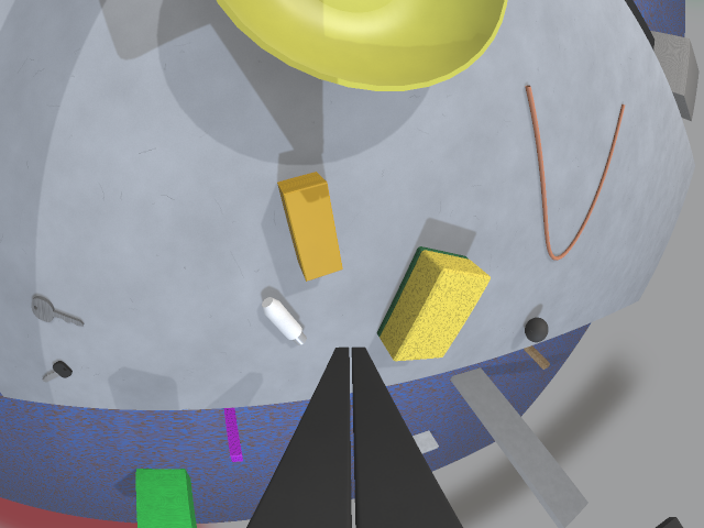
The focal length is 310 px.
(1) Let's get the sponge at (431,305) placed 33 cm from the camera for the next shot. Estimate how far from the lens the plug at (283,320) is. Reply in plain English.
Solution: The z-distance from the camera to the plug at (283,320) is 23.4 cm.
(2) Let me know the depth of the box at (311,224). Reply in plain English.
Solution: The distance from the camera to the box at (311,224) is 18.8 cm.
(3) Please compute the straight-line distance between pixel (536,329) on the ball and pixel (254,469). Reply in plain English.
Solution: Going straight from pixel (536,329) on the ball to pixel (254,469) covers 263.6 cm.
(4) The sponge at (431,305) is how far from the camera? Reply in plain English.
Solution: The range from the camera to the sponge at (431,305) is 24.9 cm.
